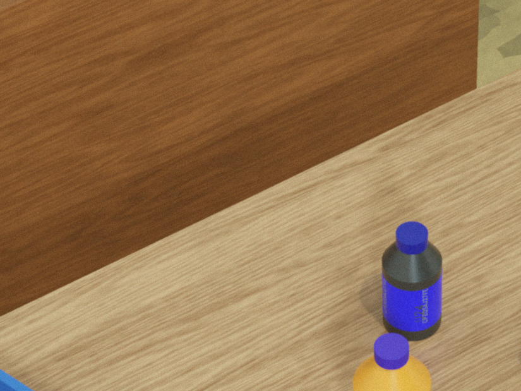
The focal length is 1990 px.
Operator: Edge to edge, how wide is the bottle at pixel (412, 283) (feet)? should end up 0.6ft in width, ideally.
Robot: 0.2ft
